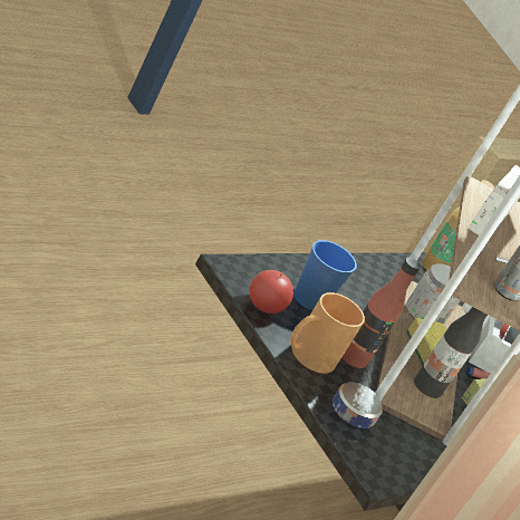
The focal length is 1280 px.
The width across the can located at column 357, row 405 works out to 0.08m.
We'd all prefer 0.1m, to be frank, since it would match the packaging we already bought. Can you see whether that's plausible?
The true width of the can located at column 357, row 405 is 0.08m.
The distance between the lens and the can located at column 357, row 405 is 2.19m.
